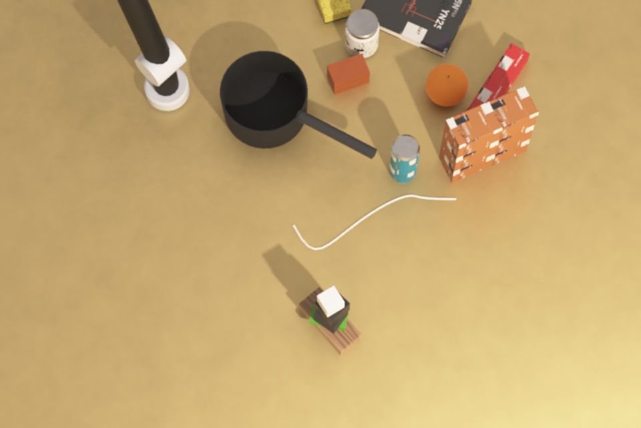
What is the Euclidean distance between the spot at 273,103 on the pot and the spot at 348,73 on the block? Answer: 0.16m
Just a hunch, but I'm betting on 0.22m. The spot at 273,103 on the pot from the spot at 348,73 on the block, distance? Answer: 0.16m
